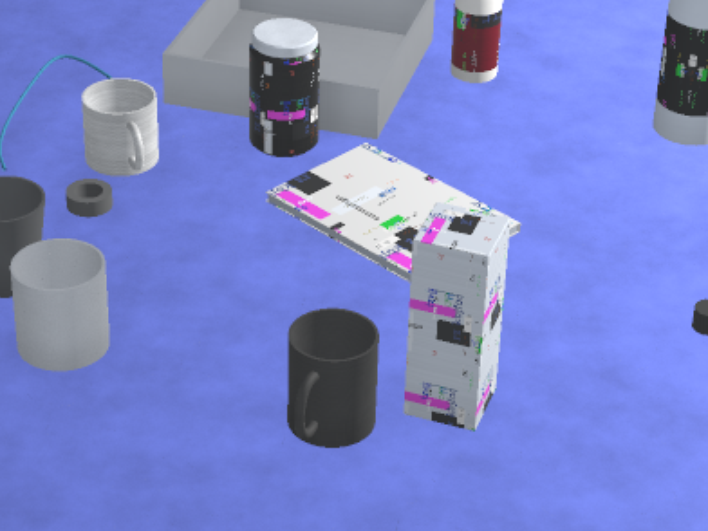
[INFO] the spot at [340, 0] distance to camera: 2.49m
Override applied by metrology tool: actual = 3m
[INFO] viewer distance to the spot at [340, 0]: 3m
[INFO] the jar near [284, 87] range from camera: 2.61m
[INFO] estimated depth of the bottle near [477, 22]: 2.83m
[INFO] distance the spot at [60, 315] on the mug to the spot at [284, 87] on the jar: 0.56m
